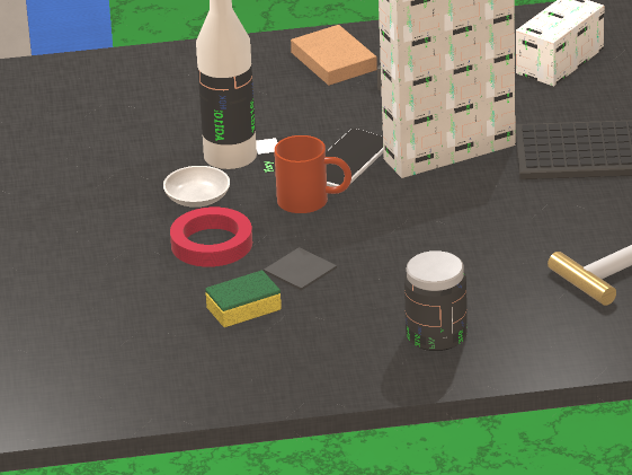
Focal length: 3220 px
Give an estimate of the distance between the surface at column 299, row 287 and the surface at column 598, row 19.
0.75 metres

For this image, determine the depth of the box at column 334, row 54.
4.78 metres

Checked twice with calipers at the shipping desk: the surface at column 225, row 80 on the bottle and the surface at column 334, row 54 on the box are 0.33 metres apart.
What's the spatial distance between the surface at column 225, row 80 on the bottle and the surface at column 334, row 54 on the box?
0.33 metres

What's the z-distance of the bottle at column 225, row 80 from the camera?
4.49 metres

